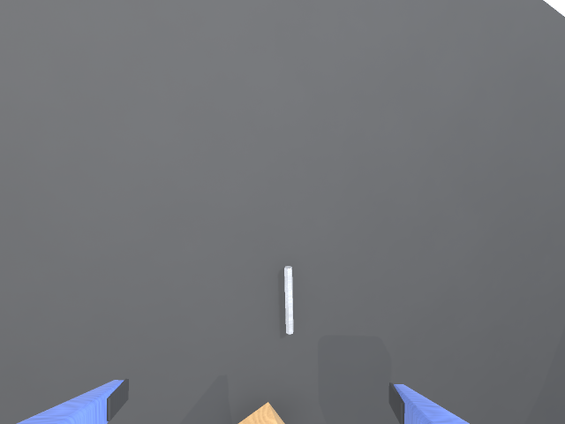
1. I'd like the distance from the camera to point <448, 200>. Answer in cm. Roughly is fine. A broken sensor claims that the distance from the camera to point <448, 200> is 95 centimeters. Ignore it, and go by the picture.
Approx. 37 centimeters
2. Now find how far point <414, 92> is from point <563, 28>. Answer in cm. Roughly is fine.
Approx. 17 centimeters
